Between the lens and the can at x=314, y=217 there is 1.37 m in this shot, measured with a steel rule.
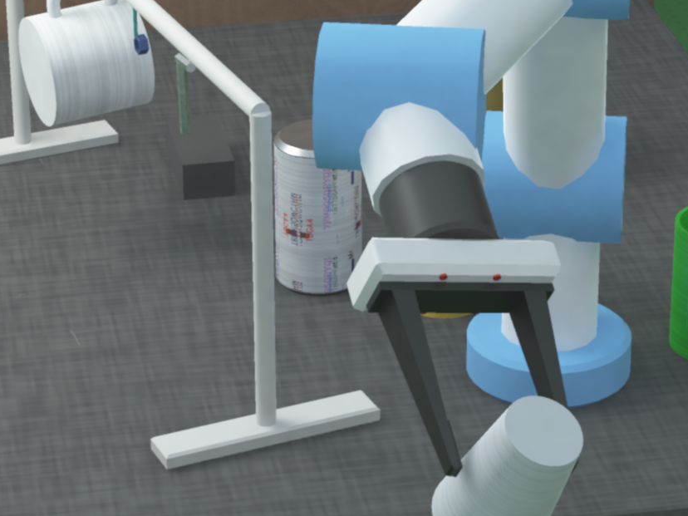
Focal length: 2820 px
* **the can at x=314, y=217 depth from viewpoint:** 1.37 m
